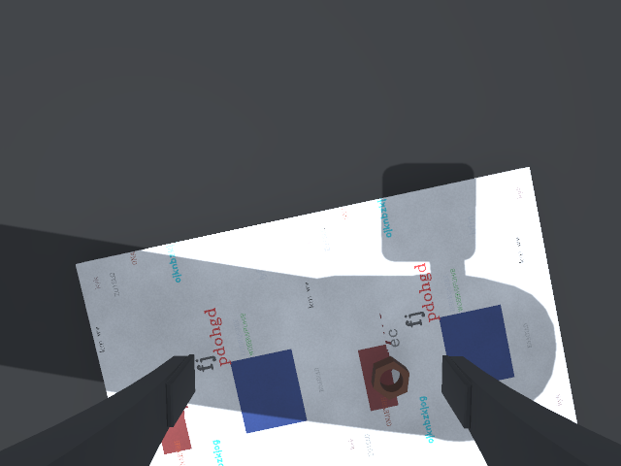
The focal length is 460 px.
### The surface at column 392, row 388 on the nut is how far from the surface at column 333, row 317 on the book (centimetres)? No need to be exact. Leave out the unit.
4

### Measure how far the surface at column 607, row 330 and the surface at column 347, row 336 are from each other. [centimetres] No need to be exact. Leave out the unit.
13

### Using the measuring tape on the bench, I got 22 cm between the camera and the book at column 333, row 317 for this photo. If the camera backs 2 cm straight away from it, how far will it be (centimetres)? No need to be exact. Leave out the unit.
24

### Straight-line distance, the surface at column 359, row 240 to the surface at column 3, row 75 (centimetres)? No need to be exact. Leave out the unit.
19

